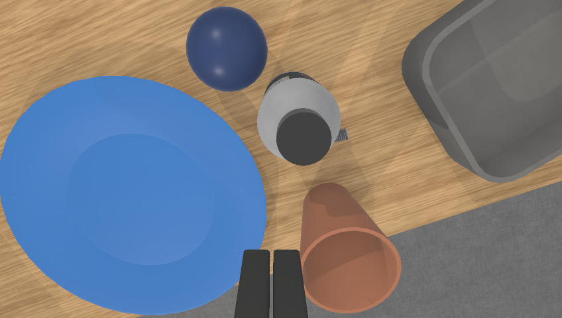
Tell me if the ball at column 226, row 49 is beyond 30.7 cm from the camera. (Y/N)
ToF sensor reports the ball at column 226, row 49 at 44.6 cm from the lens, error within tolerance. Y
